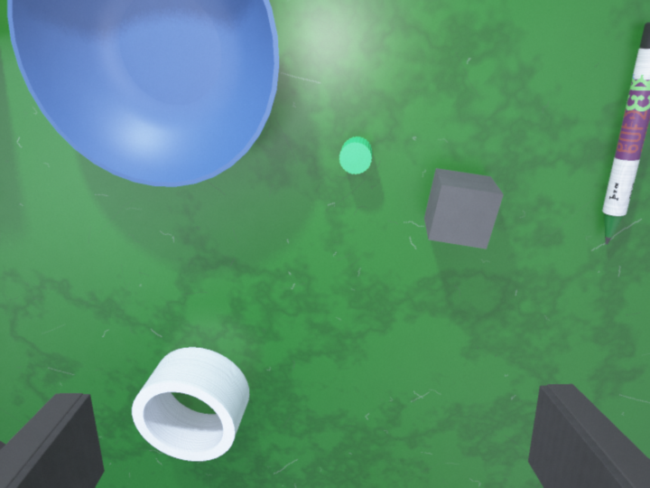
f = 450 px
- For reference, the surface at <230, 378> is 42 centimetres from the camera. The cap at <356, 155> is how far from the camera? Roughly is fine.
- That's 31 centimetres.
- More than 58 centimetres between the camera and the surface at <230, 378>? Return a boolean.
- false
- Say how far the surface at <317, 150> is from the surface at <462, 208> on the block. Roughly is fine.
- Straight line: 11 centimetres.
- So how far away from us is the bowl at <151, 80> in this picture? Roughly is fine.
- 32 centimetres from the camera.
